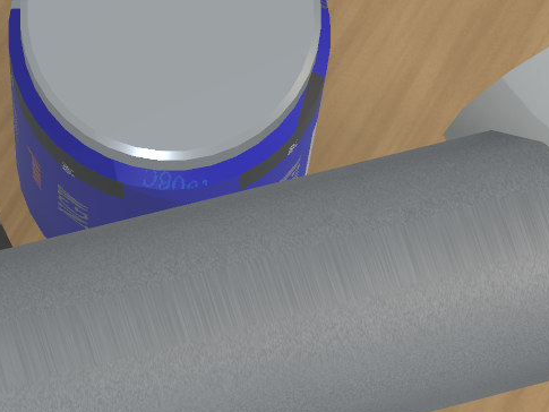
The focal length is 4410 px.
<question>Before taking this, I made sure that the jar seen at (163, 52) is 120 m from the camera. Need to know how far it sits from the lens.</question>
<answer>About 118.2 cm, going by the photo. Is 120 m a typo?</answer>
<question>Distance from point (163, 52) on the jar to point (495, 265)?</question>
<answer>approx. 24.3 cm</answer>
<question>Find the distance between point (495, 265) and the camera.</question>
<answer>approx. 95.8 cm</answer>
